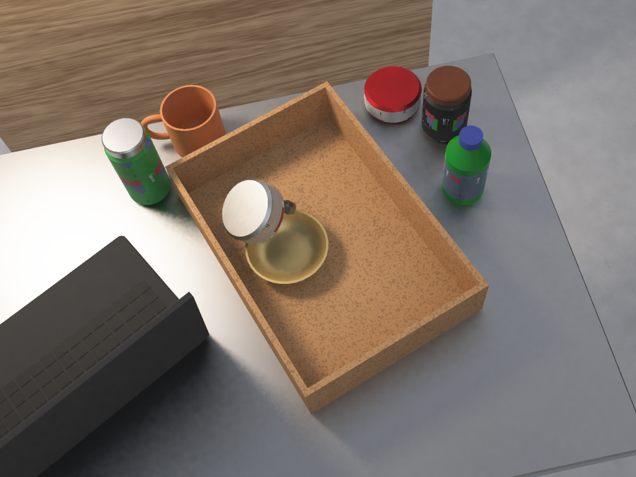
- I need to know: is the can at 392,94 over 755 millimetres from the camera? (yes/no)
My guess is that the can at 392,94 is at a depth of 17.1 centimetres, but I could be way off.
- yes
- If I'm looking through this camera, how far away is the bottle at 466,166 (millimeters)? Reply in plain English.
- In camera coordinates, the bottle at 466,166 has a depth of 994 millimetres.
